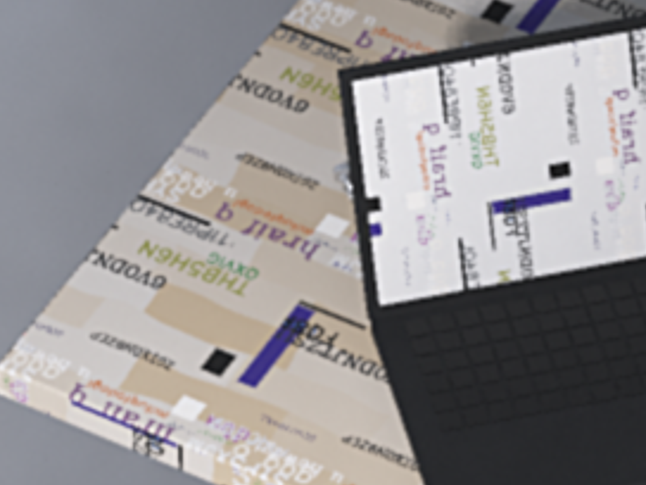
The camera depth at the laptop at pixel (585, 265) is 4.78 metres.
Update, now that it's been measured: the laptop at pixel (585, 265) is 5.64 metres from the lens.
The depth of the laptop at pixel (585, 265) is 5.64 metres.
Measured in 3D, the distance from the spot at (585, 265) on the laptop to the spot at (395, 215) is 0.18 metres.
